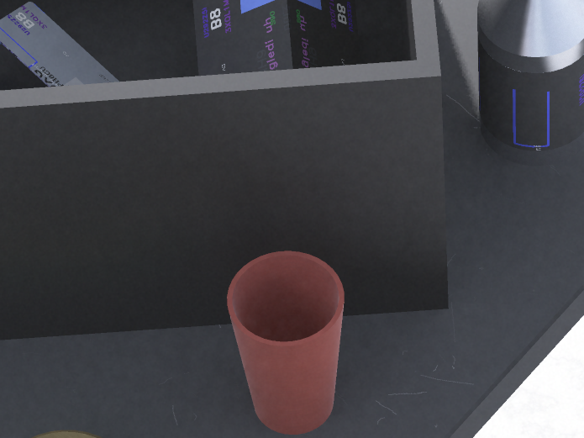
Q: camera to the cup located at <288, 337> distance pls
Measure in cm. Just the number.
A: 263
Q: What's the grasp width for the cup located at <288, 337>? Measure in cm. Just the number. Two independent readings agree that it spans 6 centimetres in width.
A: 6
